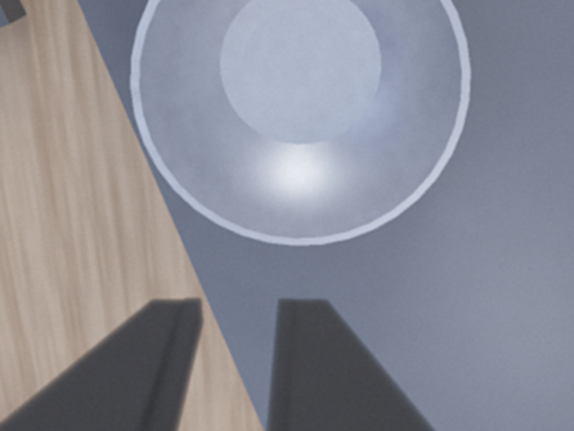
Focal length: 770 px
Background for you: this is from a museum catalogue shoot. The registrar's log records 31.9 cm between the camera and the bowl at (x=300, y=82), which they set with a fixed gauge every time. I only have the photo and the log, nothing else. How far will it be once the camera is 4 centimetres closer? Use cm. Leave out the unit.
27.9

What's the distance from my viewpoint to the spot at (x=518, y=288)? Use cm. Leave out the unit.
36.1

